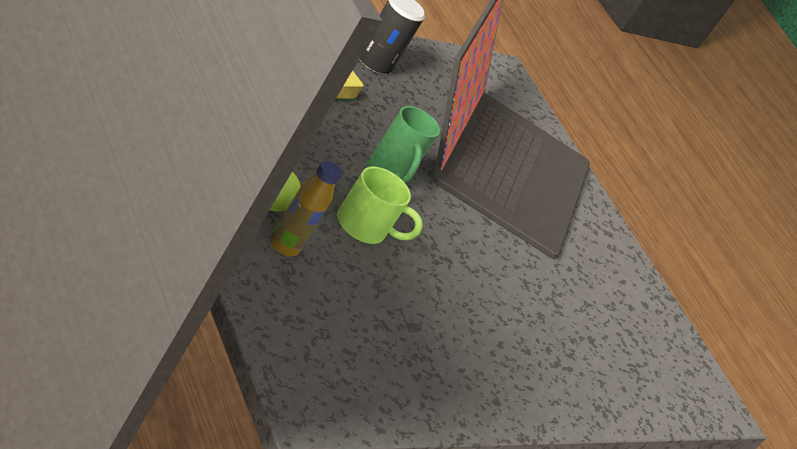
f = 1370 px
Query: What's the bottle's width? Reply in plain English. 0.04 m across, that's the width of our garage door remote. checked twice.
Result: Width-wise, the bottle comes in at 0.04 m.
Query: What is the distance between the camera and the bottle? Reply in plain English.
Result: The range from the camera to the bottle is 1.74 m.
